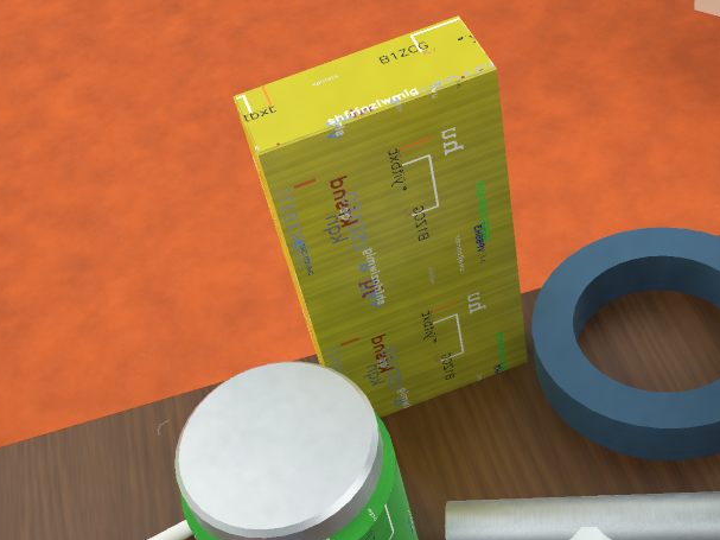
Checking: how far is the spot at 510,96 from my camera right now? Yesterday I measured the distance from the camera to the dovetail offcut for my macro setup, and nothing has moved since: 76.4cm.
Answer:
The spot at 510,96 sits about 168.1cm away.
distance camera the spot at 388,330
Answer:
It's roughly 48.7cm from the lens.
